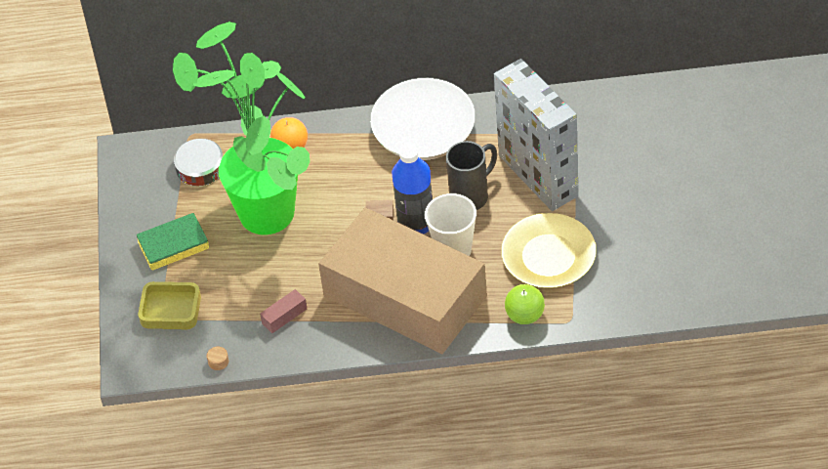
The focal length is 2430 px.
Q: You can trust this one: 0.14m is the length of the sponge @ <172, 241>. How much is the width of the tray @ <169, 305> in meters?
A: roughly 0.13m
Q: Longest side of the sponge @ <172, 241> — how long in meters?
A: 0.14m
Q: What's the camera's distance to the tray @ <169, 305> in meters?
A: roughly 5.29m
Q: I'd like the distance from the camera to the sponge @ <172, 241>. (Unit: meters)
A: roughly 5.36m
